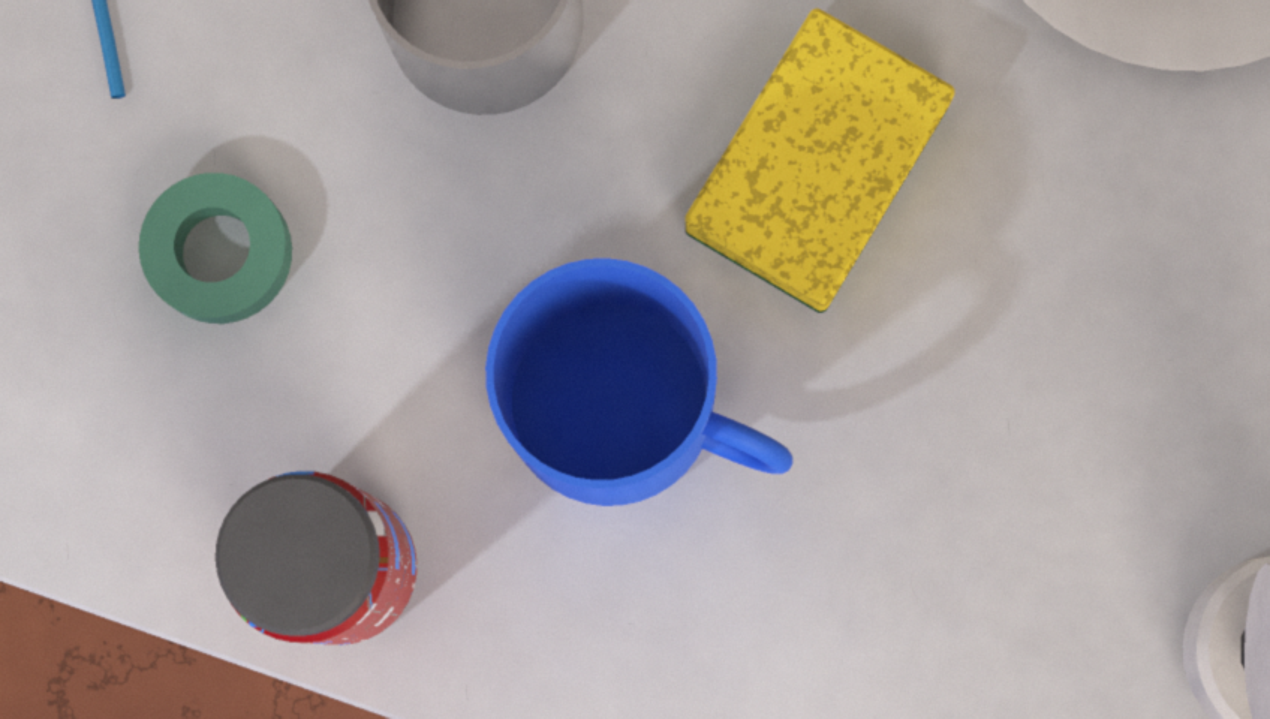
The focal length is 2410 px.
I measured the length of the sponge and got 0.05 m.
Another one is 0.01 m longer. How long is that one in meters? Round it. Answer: 0.06 m
